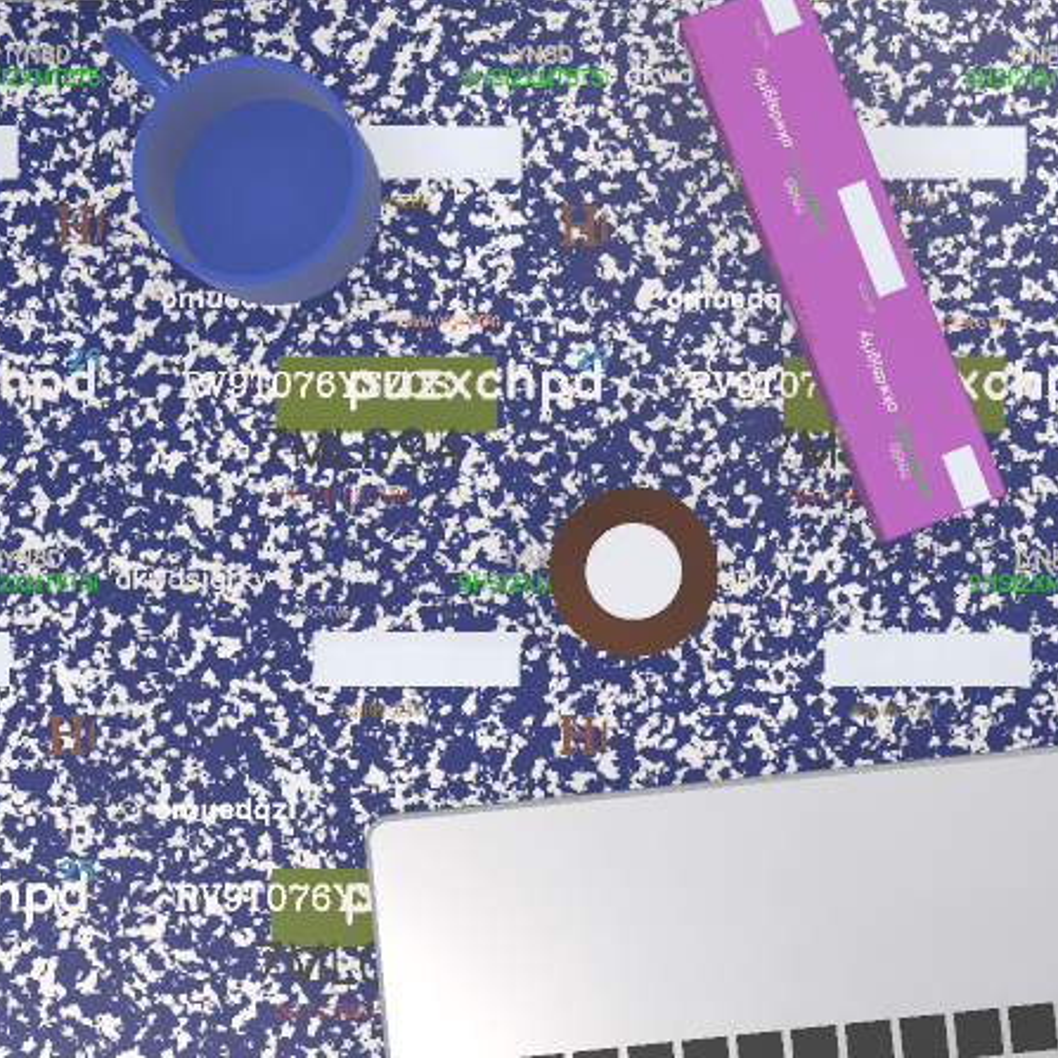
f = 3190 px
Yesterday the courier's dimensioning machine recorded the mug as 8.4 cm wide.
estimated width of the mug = 8.4 cm
